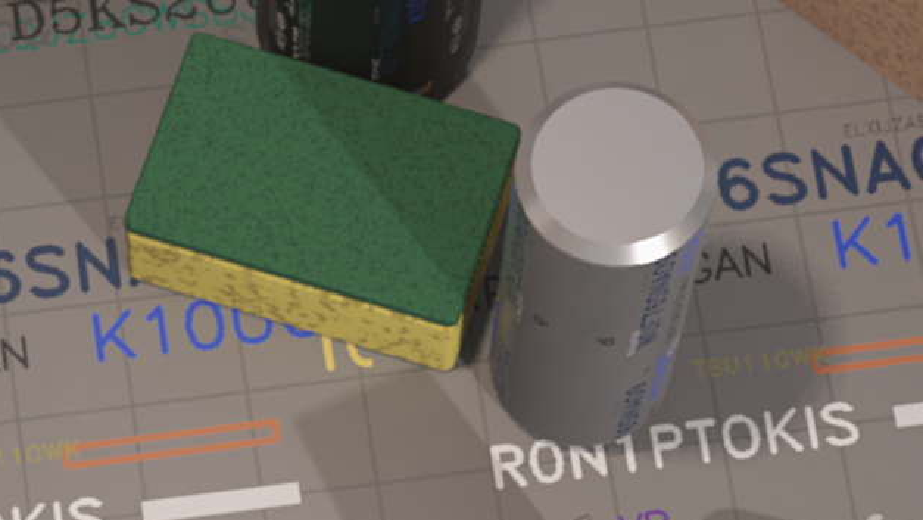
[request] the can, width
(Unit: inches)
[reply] Approximately 2 inches.
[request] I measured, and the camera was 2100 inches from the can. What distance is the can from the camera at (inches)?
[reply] It looks closer to 40.1 inches, so I'd double-check that 2100 inches.
